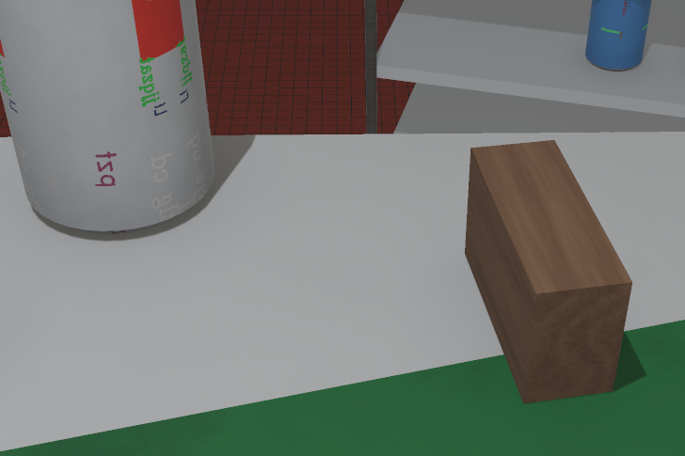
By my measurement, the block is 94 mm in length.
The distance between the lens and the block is 354 mm.
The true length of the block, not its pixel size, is 94 mm.
